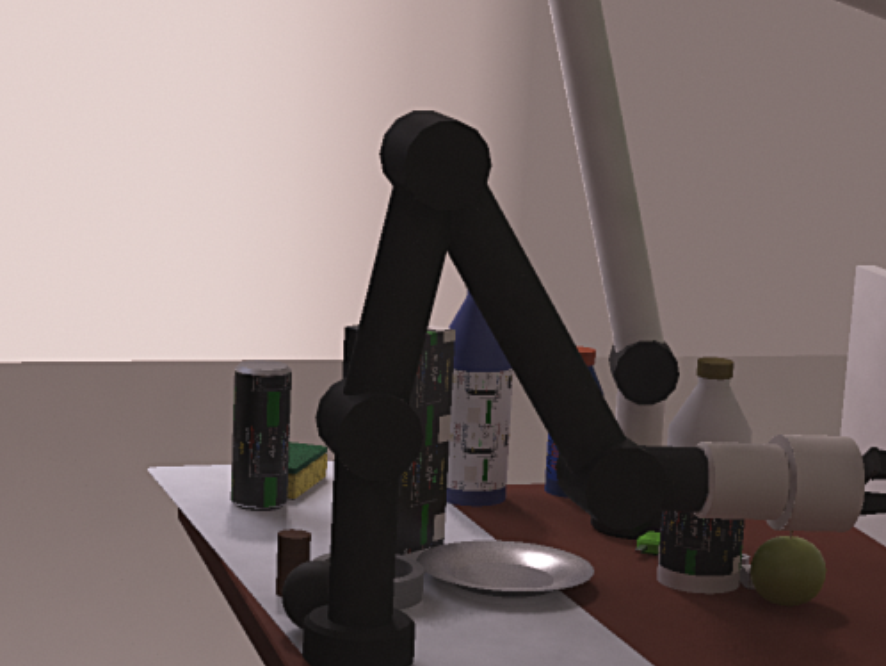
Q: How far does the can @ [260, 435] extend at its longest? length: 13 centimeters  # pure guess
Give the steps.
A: Depth ≈ 219.7 cm
Edges: (258, 510), (263, 361)
Size in the image = √((263 − 258)² + (510 − 361)²) = 149 px
Focal length ≈ 2380 px
True size = depth × size in the image / focal length = 219.7 × 149 / 2380 = 13.8 cm
